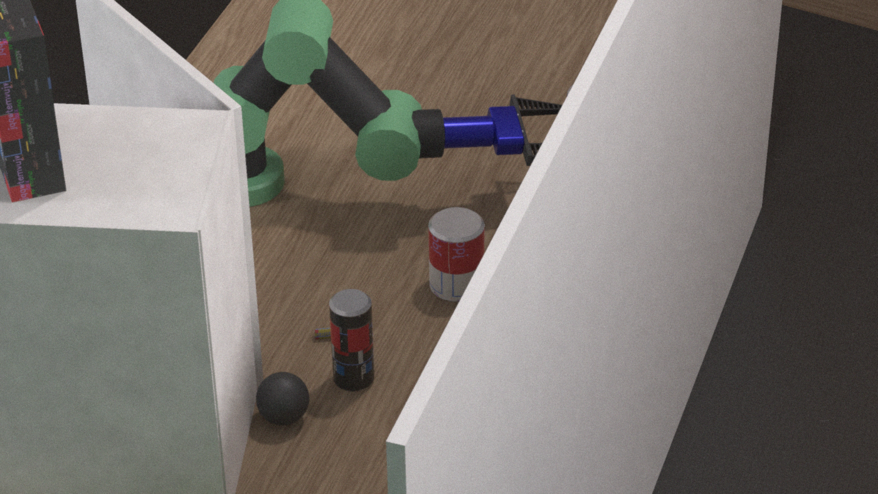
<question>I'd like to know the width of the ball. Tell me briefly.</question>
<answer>Close to 0.2ft.</answer>
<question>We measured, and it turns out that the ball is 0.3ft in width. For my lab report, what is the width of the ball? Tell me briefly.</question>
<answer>0.3ft wide.</answer>
